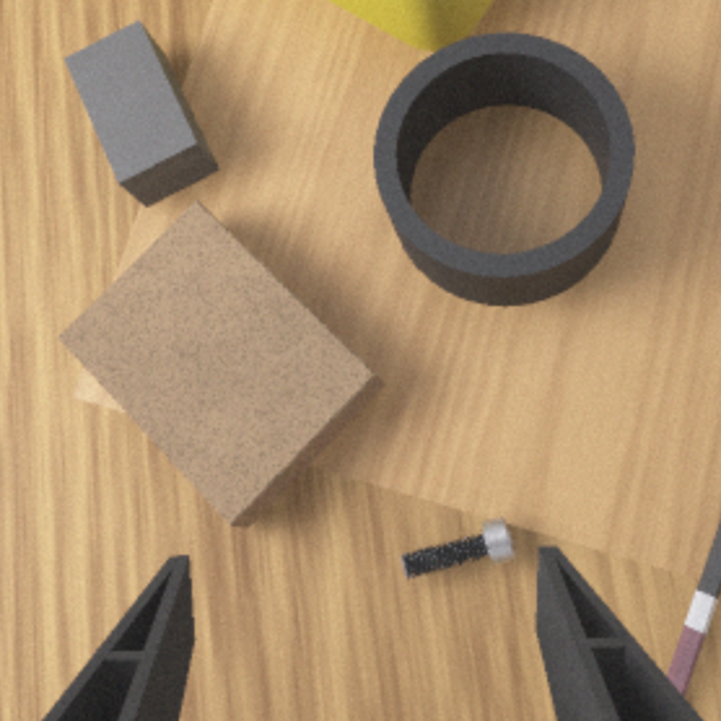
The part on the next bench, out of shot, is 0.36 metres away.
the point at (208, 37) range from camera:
0.441 metres
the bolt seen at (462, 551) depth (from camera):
0.379 metres
